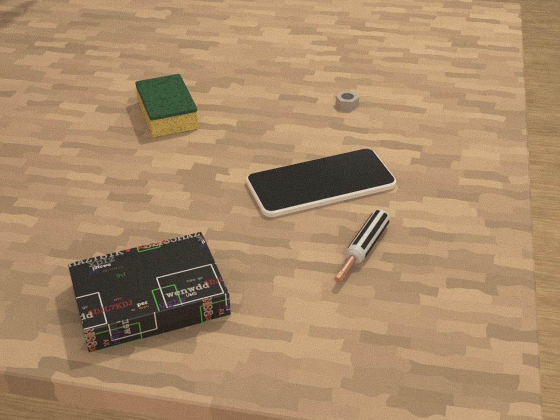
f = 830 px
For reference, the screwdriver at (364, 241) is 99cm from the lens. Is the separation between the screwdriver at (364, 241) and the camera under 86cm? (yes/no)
No.
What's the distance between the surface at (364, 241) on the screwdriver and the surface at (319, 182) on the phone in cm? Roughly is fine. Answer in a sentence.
Measured point to point, the surface at (364, 241) on the screwdriver and the surface at (319, 182) on the phone are 14cm apart.
